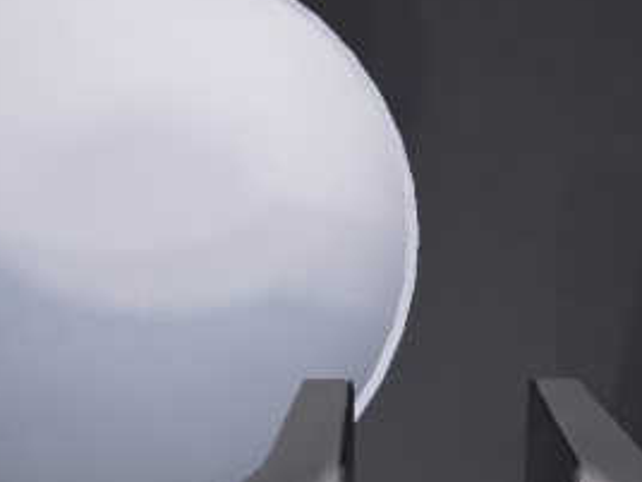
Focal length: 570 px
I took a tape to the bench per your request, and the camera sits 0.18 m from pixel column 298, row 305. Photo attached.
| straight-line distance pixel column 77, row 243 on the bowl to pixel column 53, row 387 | 0.04 m |
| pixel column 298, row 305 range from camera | 0.18 m |
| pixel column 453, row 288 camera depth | 0.19 m |
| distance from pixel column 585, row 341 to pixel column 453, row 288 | 0.05 m |
